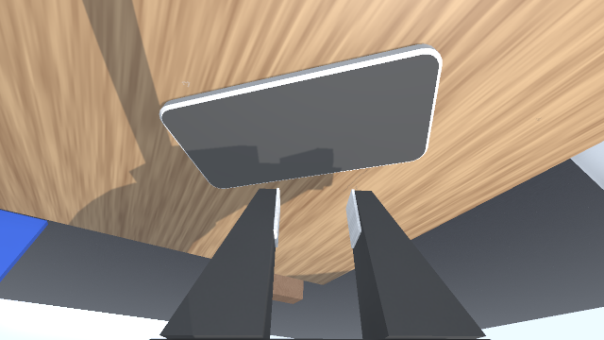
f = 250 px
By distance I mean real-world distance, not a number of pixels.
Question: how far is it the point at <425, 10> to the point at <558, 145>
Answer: In the real scene, the point at <425, 10> and the point at <558, 145> are separated by 134 mm, point to point.

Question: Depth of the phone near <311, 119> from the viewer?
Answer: The scene depth at the phone near <311, 119> is 136 mm.

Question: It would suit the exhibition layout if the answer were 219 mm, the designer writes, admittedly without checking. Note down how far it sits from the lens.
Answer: The scene depth at the phone near <311, 119> is 136 mm.

